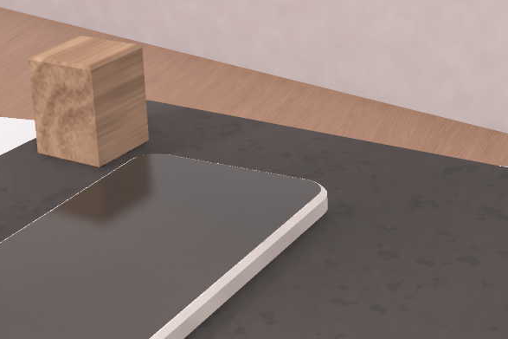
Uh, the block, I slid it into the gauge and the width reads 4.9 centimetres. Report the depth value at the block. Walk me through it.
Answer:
Physical size = 4.9 cm, as given
Edge pixels: (33, 105), (145, 97)
Size in pixels = √((145 - 33)² + (105 - 97)²) = 112 px
Focal length ≈ 1250 px
Distance from the camera = focal length × physical size / size in pixels = 1250 × 4.9 / 112 = 54.7 cm
